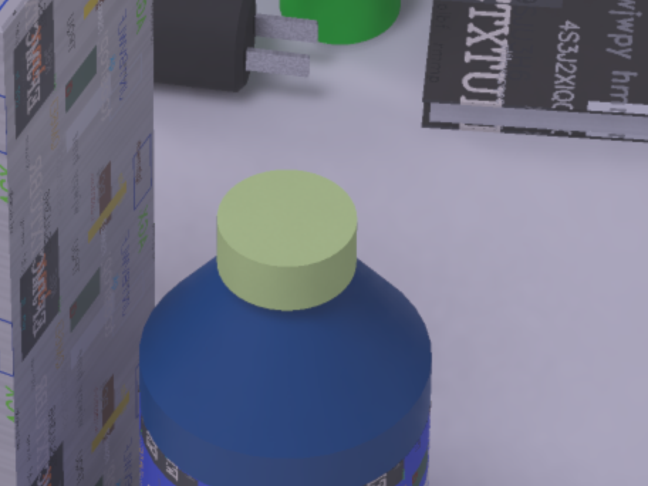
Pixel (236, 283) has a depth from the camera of 1.4m.
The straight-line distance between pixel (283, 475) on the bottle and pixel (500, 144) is 0.2m.
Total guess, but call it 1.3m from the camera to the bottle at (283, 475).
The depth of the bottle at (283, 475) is 1.4m.
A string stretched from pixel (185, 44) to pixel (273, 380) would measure 0.2m.
